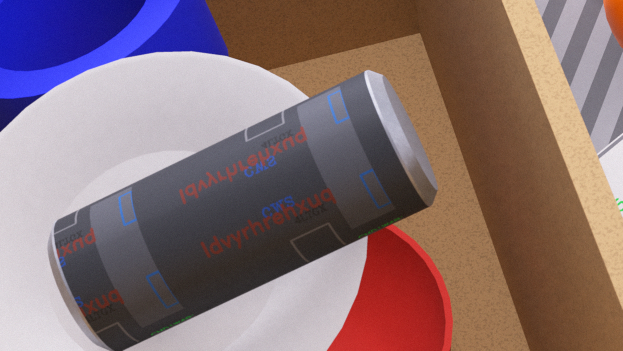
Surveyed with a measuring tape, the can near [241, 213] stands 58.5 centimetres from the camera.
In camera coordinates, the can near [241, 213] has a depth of 58.5 centimetres.
